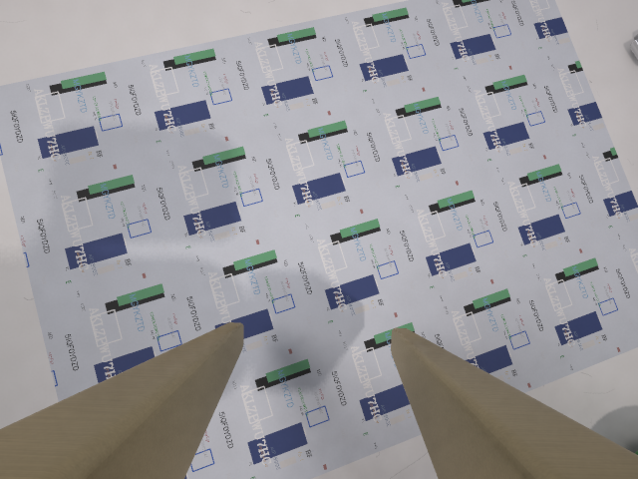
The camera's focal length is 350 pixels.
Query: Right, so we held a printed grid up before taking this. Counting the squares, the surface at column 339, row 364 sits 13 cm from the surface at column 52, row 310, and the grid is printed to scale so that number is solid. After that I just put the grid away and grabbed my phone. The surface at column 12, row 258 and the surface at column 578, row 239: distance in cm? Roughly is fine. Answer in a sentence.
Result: It comes to 28 cm.
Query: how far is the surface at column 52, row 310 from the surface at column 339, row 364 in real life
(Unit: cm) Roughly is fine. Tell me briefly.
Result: According to the information above, 13 cm.
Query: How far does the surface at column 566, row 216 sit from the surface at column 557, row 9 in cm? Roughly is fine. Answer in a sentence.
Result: It comes to 12 cm.
